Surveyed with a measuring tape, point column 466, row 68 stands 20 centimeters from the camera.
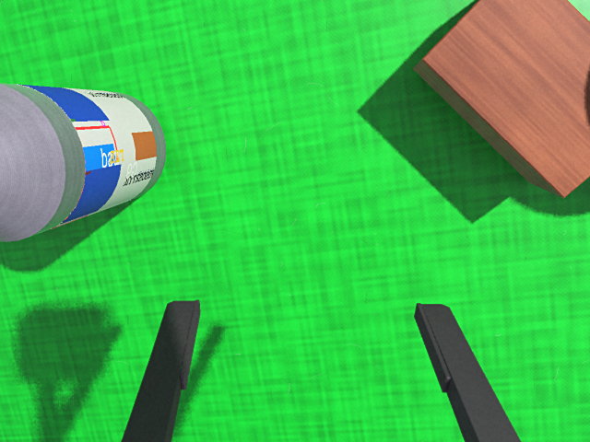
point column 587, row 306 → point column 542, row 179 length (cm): 9.1
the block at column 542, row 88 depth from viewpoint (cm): 19.8
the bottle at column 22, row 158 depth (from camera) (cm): 17.2
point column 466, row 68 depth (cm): 20
